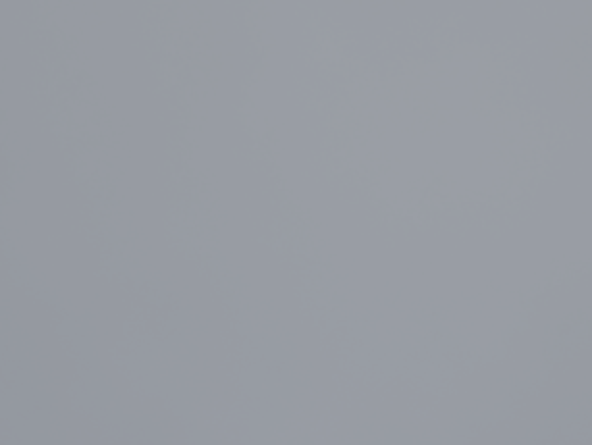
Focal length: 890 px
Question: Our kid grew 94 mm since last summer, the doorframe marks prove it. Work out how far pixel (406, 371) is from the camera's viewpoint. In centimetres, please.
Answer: Approximately 17.4 cm

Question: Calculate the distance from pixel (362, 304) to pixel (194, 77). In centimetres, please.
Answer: Approximately 5.2 cm

